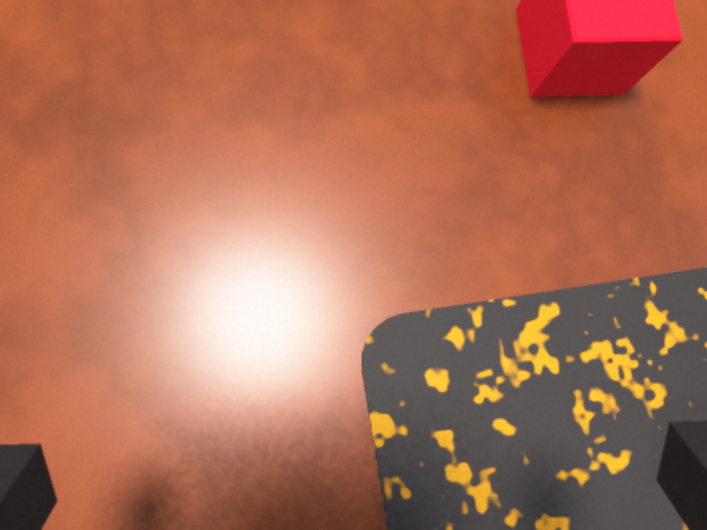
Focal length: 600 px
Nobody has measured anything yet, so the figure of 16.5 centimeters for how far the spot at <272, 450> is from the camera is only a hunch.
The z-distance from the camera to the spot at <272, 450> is 18.5 centimeters.
